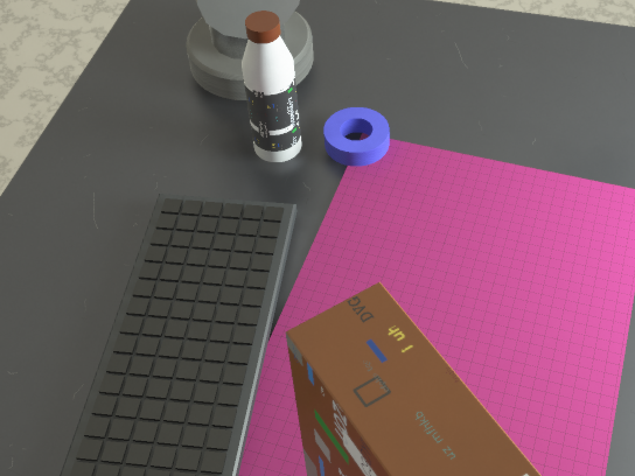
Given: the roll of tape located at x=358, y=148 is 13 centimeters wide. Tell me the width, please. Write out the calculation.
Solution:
Actual span = 13.0 cm (your figure)
No estimate is needed, so the answer is 13.0 cm.
